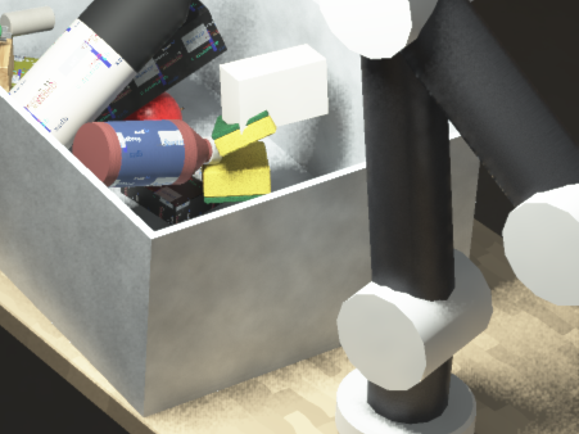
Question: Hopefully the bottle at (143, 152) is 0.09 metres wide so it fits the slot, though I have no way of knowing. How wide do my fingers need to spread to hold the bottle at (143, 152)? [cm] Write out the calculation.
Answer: Distance from the camera ~ 335.6 cm
Edge pixels: (145, 121), (148, 185)
Size in pixels = sqrt((148 - 145)**2 + (185 - 121)**2) = 64 px
Focal length ~ 3180 px
Physical size = distance from the camera * size in pixels / focal length = 335.6 * 64 / 3180 = 6.8 cm
